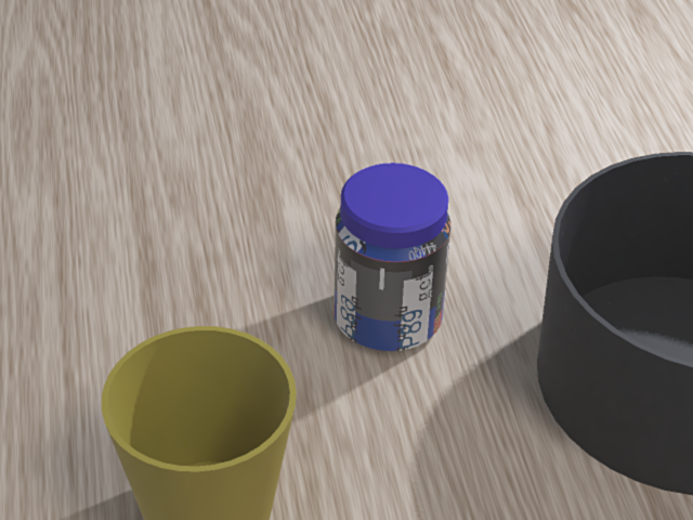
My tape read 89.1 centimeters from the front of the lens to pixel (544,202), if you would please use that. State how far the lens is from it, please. It's 89.1 centimeters away.
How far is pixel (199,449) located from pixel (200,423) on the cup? It comes to 1.7 centimeters.
